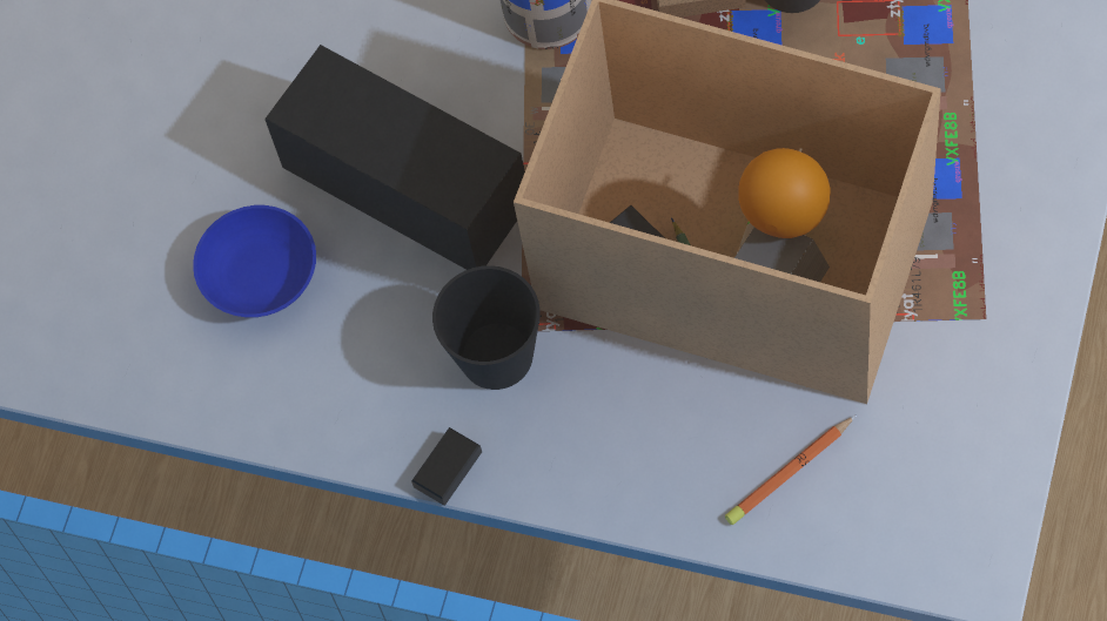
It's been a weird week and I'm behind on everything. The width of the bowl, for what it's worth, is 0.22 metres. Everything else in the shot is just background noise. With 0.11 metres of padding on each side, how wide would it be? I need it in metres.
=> 0.44 metres
